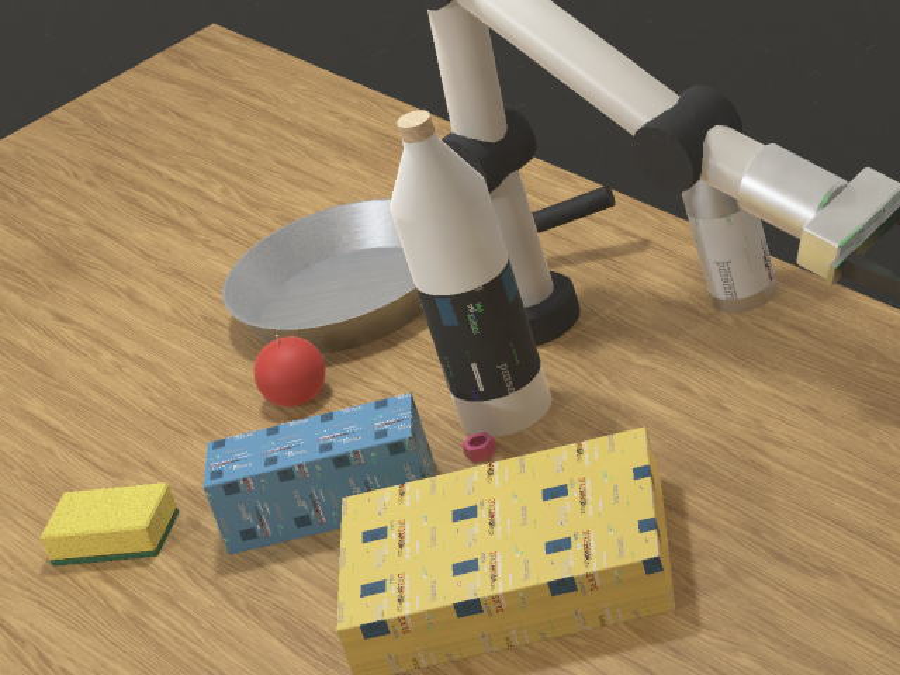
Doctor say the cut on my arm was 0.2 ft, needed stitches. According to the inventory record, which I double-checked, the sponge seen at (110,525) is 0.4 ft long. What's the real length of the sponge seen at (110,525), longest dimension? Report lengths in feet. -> 0.4 ft
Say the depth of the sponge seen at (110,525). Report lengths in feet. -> approx. 9.9 ft
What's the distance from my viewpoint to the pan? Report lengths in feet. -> approx. 11.1 ft
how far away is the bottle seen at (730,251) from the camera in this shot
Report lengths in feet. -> approx. 10.1 ft
